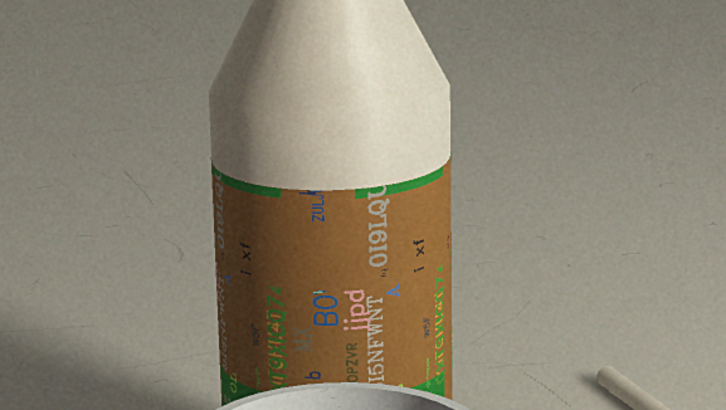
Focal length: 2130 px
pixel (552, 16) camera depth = 122.7 centimetres
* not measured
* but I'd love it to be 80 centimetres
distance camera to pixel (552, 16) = 122.7 centimetres
